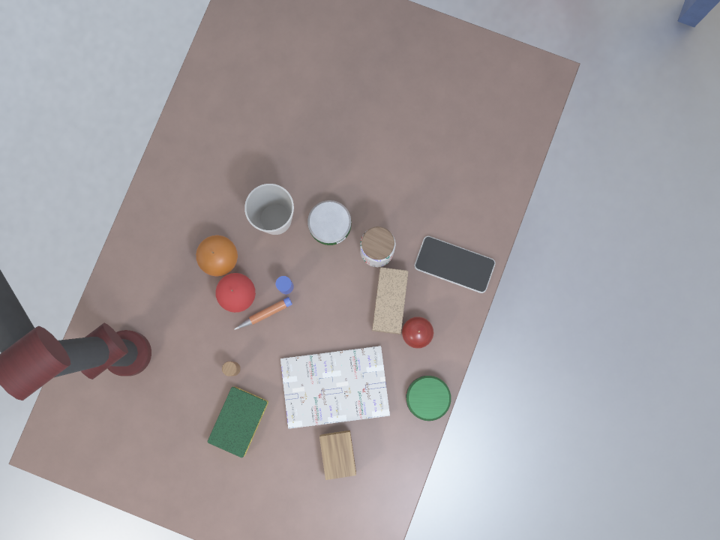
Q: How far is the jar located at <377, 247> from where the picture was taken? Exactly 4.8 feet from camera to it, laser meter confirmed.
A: 4.8 feet.
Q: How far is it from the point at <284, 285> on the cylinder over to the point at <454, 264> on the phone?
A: Approx. 1.1 feet.
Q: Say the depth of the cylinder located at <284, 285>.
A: Approx. 4.9 feet.
